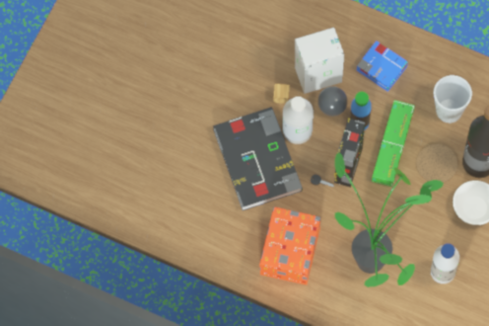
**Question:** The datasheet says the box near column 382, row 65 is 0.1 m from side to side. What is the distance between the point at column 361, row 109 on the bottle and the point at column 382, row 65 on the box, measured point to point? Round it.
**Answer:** 0.2 m

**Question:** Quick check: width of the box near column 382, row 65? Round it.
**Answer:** 0.1 m

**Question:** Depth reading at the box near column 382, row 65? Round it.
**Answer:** 5.1 m

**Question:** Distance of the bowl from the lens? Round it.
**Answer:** 5 m

